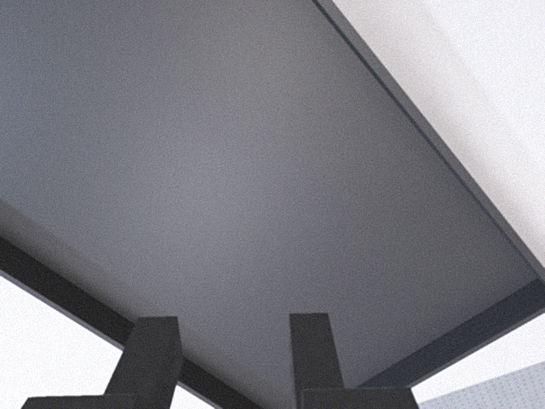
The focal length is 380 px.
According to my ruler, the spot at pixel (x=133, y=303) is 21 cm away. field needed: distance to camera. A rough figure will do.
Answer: 21 cm
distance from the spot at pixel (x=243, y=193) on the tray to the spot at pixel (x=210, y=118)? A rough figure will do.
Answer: 4 cm
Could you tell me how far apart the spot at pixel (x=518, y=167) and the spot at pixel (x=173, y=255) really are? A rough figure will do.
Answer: 17 cm
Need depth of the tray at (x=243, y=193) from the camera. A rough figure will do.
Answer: 18 cm
